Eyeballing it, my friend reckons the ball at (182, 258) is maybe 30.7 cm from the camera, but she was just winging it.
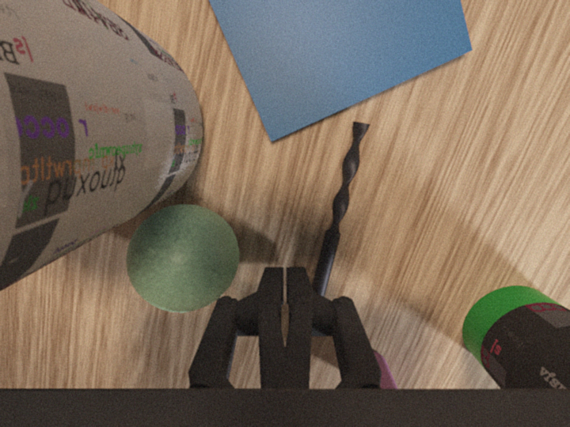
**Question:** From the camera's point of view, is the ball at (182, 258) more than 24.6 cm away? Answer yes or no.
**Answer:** no

